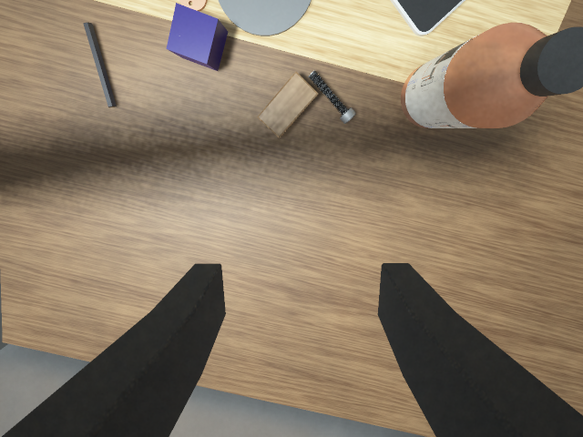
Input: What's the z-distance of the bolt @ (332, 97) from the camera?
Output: 310 millimeters.
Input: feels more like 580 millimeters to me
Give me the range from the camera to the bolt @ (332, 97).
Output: 310 millimeters.
